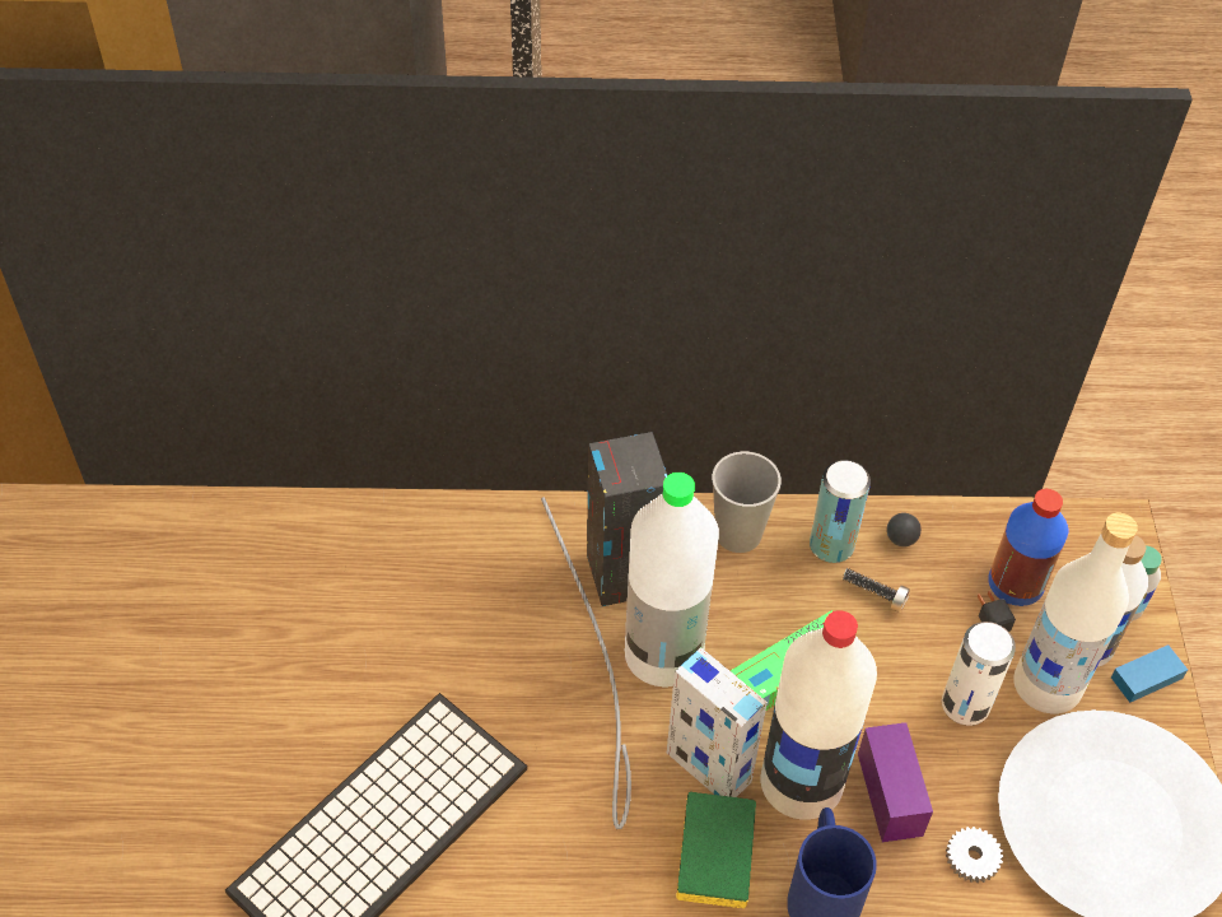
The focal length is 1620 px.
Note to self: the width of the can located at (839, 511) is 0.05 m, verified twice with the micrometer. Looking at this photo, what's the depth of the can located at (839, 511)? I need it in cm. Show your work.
Actual size ≈ 5.0 cm (given)
Endpoints: (816, 506), (861, 517)
Size in the image = √((861 − 816)² + (517 − 506)²) = 46 px
Depth = focal length × actual size / size in the image = 1620 × 5.0 / 46 = 176.1 cm
